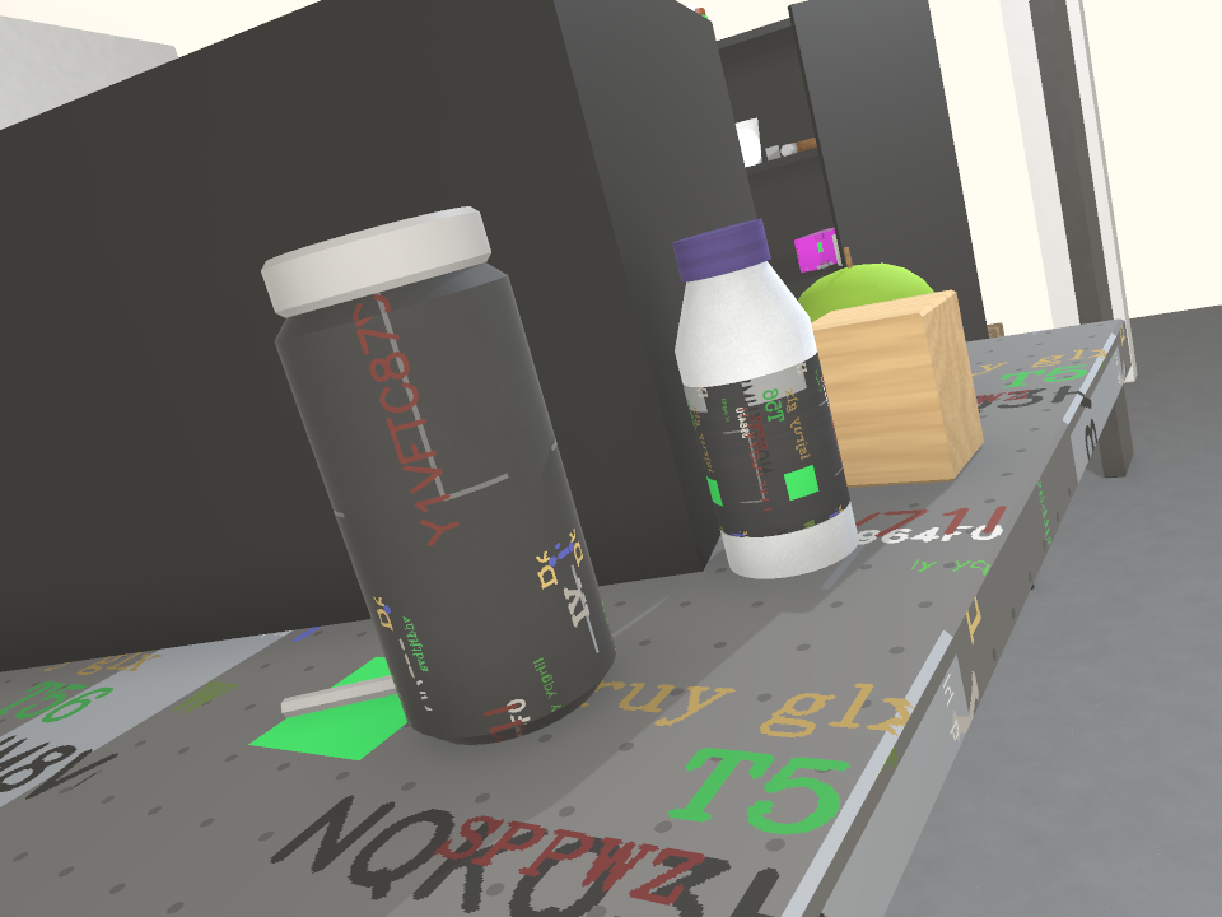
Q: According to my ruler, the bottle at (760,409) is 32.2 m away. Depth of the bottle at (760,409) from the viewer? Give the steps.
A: 32.2 m can't be right, so I'll go by the picture.
Physical size ≈ 4.4 cm
Endpoints: (691, 418), (823, 385)
Size in pixels = √((823 − 691)² + (418 − 385)²) = 136 px
Focal length ≈ 990 px
Distance = focal length × physical size ÷ size in pixels = 990 × 4.4 ÷ 136 = 32.0 cm
